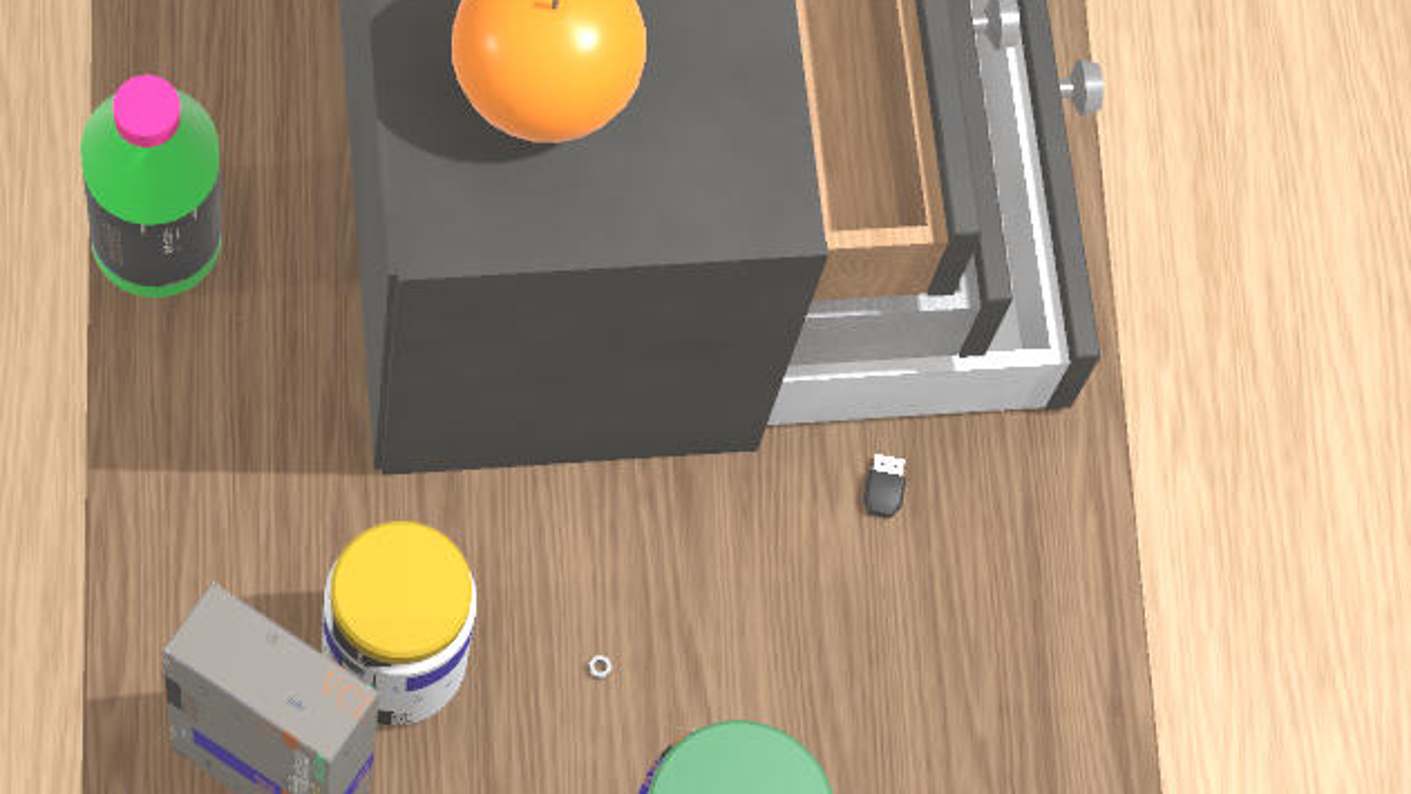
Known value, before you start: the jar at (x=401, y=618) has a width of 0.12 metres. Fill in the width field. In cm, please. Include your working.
Physical size ≈ 12.0 cm (given)
Answer: 12.0 cm
